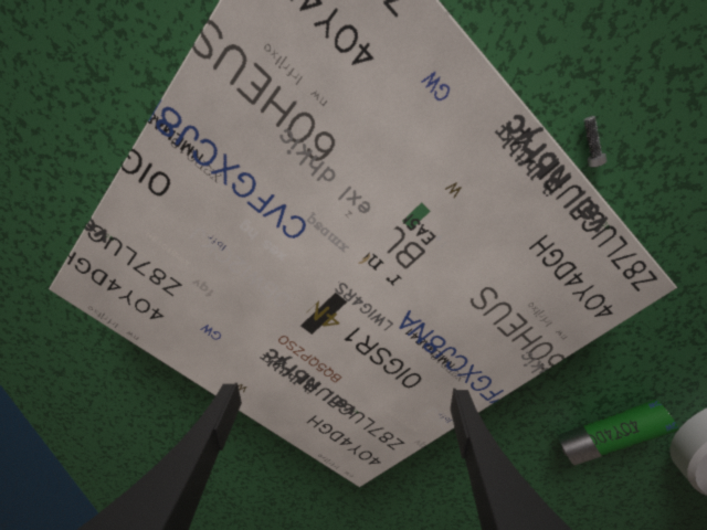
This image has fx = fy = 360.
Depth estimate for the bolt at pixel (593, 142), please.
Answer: around 17.6 centimeters
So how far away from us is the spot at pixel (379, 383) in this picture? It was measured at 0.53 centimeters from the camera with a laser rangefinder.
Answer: Roughly 20.6 centimeters. The 0.53 centimeters figure must have the wrong number or unit.
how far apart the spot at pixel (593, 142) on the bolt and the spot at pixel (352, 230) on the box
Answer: around 12.7 centimeters
